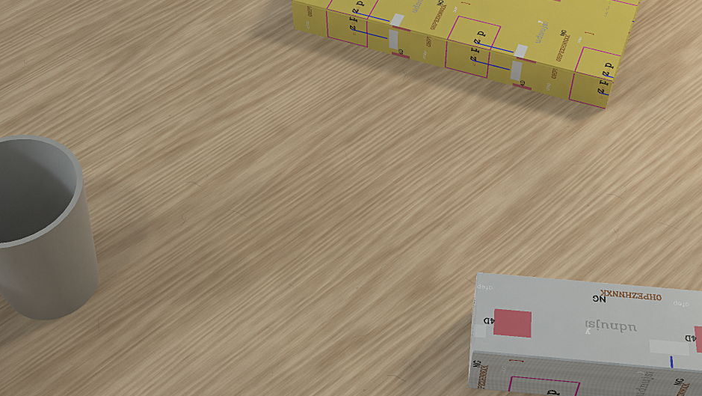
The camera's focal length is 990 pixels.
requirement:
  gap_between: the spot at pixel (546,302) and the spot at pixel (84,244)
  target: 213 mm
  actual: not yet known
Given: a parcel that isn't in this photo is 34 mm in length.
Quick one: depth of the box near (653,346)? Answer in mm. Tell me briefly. Somewhere near 479 mm.
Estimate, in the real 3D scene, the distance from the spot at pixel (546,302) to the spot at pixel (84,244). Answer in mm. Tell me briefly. Around 240 mm.
